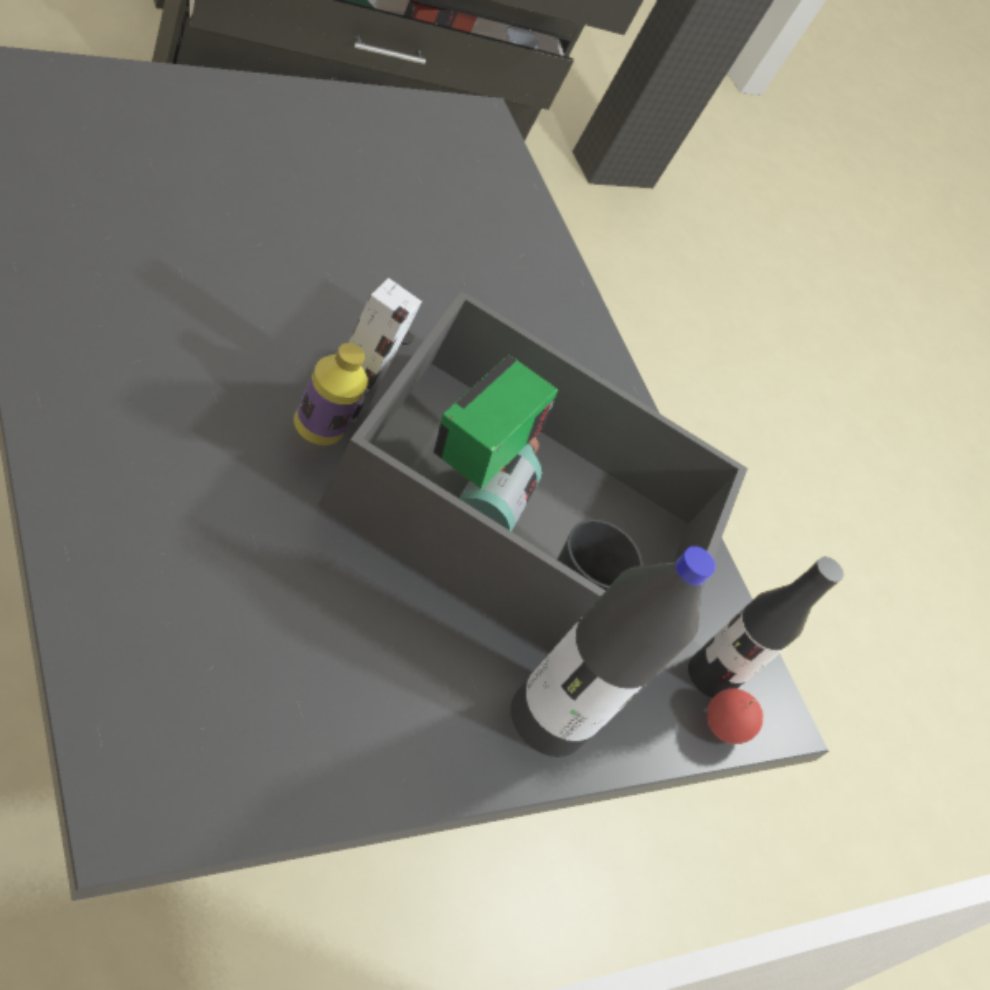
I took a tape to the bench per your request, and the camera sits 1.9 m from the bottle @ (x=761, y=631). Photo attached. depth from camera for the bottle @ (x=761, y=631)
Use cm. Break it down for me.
Depth ≈ 190.0 cm (your figure)
So the depth is 190.0 cm.
